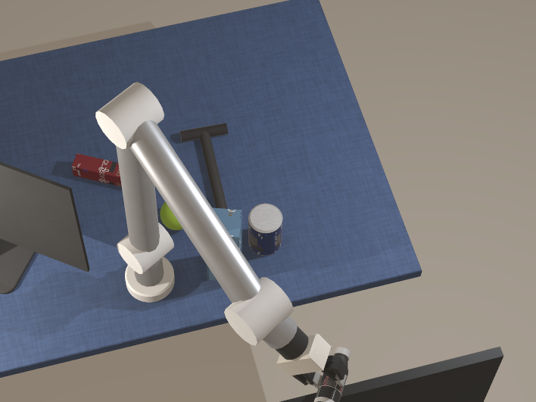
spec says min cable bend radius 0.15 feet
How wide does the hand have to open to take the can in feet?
The can: about 0.2 feet.
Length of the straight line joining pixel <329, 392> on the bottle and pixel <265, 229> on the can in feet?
I'd say 1.8 feet.
